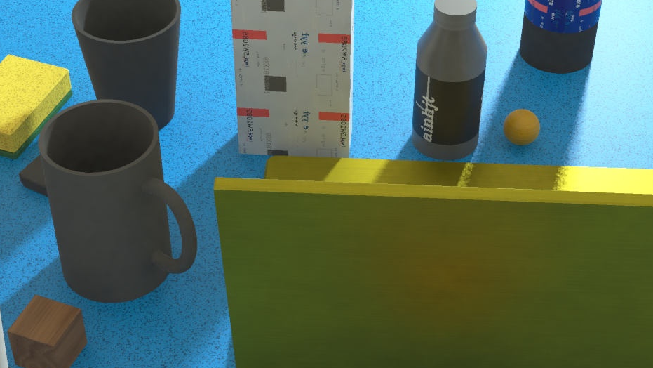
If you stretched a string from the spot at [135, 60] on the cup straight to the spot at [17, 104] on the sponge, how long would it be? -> 4.4 in.
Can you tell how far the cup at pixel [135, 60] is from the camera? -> 36.4 in.
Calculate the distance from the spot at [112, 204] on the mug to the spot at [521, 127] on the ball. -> 12.9 in.
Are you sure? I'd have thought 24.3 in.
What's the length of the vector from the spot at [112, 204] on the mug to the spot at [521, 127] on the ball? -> 12.9 in.
